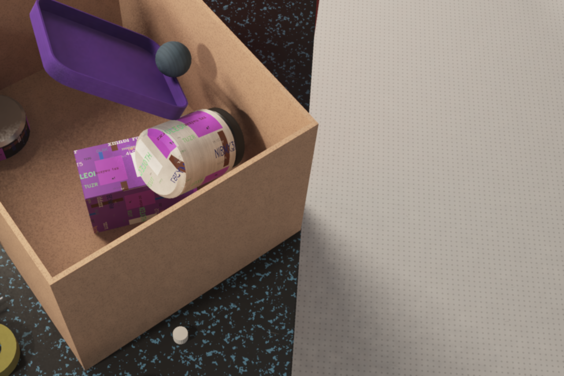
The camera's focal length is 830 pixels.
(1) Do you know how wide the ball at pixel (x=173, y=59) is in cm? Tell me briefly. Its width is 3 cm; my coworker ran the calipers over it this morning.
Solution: Using the given value, 3cm.
